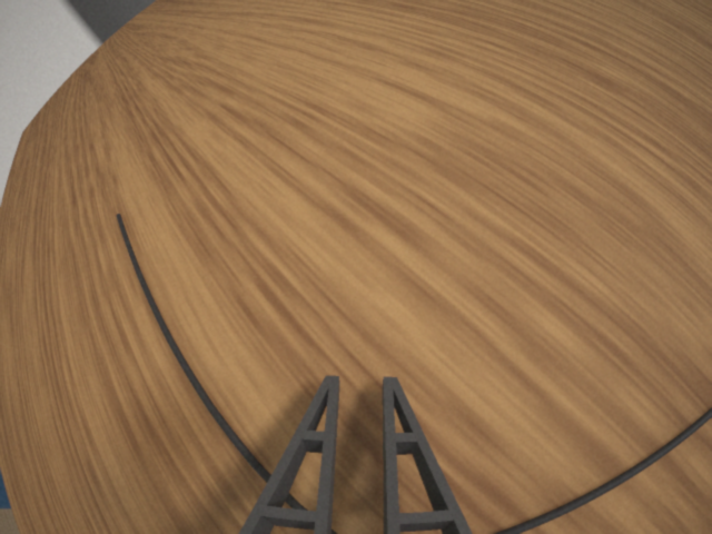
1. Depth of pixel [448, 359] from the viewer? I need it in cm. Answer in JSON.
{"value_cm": 10.7}
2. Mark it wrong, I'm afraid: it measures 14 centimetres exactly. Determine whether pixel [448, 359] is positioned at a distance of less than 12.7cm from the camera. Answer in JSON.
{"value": false}
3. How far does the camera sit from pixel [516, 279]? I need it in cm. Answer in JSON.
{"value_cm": 14.6}
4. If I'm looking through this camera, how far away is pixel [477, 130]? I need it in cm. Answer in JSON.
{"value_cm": 18.5}
